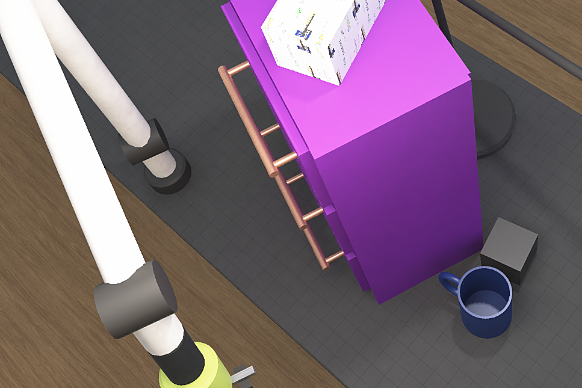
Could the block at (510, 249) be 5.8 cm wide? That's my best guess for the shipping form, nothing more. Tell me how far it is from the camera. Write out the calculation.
True size ~ 6.4 cm
Edges: (487, 240), (531, 261)
Apparent size = sqrt((531 - 487)**2 + (261 - 240)**2) = 49 px
Focal length ~ 840 px
Distance from the camera = focal length * true size / apparent size = 840 * 6.4 / 49 = 109.7 cm
